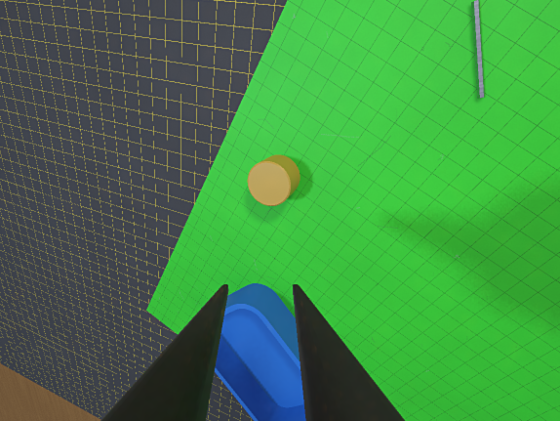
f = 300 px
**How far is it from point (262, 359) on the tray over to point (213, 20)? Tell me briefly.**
About 304 millimeters, straight-line.

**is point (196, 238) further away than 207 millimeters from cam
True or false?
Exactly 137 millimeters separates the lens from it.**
False.

